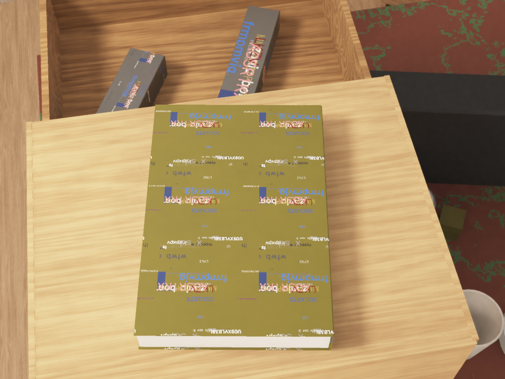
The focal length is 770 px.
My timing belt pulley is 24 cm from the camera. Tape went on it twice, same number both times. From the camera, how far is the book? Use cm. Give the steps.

Physical size ≈ 16.9 cm
Endpoints: (144, 226), (328, 227)
Size in pixels = sqrt((328 - 144)^2 + (227 - 226)^2) = 184 px
Depth = focal length * physical size / size in pixels = 770 * 16.9 / 184 = 70.7 cm
